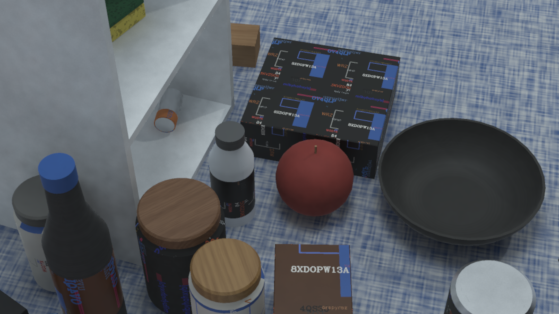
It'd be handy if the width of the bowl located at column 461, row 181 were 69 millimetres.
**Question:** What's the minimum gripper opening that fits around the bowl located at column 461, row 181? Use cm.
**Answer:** Roughly 17.6 cm

